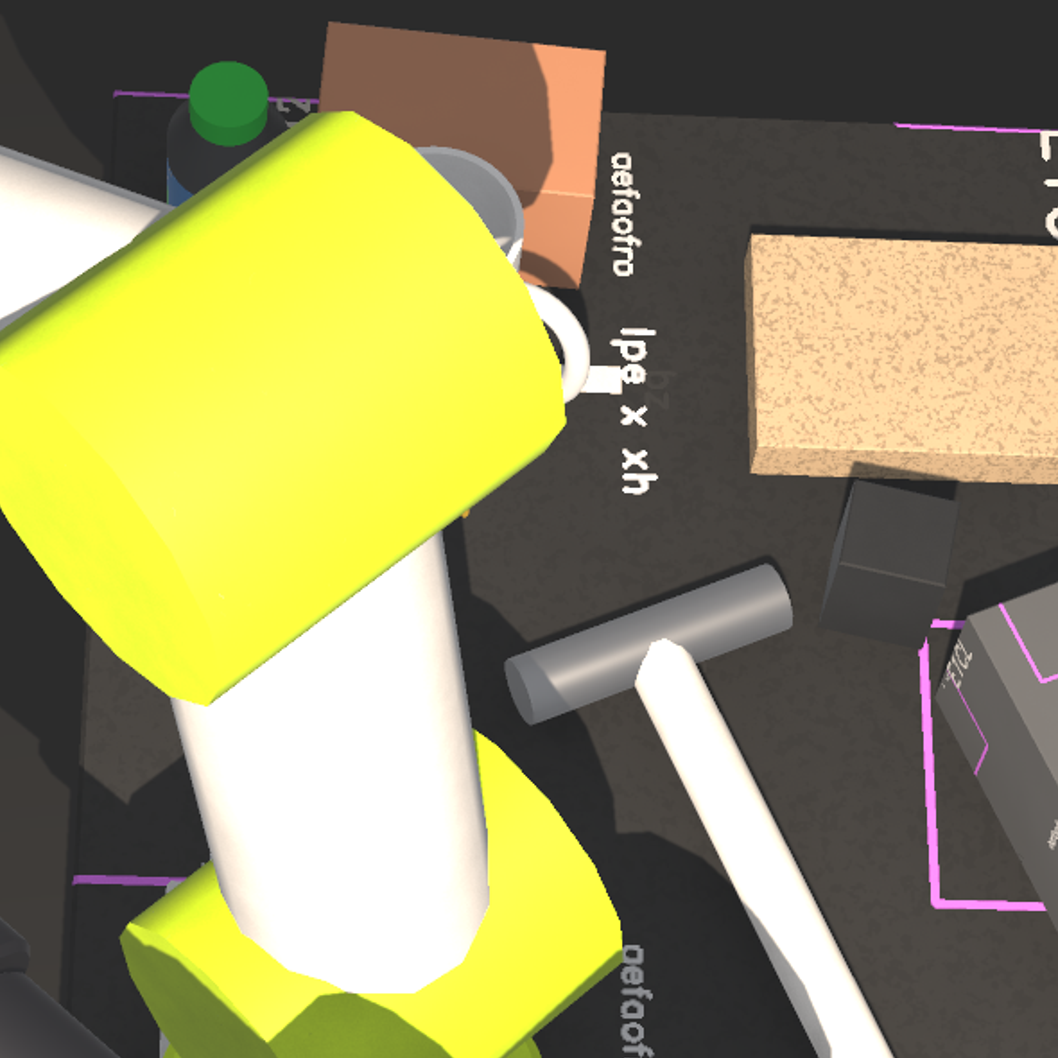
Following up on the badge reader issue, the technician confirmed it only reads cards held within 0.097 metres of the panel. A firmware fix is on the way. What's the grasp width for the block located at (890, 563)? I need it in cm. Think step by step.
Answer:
Depth ≈ 149.9 cm
Edge pixels: (832, 552), (946, 577)
Size in pixels = √((946 − 832)² + (577 − 552)²) = 117 px
Focal length ≈ 3960 px
True size = depth × size in pixels ÷ focal length = 149.9 × 117 ÷ 3960 = 4.4 cm
